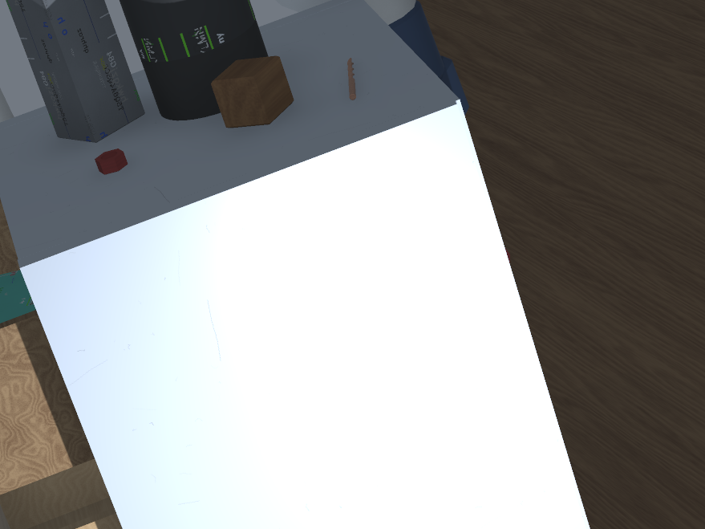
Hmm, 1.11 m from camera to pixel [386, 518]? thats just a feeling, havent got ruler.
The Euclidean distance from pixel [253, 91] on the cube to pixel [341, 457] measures 0.22 m.
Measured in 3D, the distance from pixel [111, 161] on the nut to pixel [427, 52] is 0.32 m.
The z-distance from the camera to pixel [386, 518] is 1.46 m.
